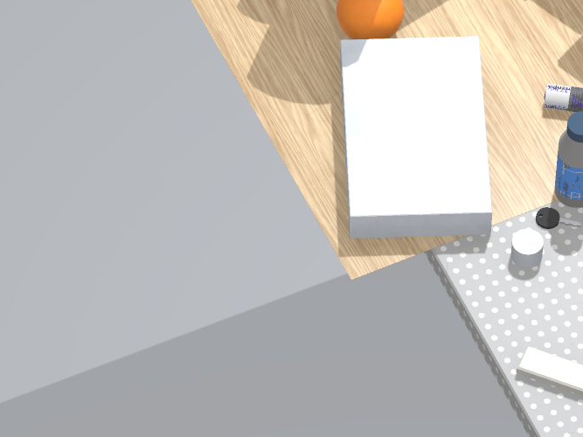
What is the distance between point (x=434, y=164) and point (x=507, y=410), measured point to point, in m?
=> 1.05
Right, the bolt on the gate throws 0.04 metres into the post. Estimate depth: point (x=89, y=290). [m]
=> 5.72
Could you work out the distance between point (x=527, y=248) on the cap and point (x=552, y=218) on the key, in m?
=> 0.06
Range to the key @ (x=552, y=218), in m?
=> 4.62
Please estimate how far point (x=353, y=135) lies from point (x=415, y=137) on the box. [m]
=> 0.06
